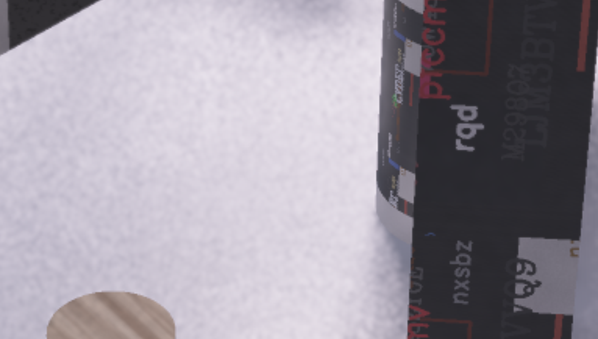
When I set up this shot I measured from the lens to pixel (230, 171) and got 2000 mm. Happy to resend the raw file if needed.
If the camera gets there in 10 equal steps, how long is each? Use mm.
200 mm
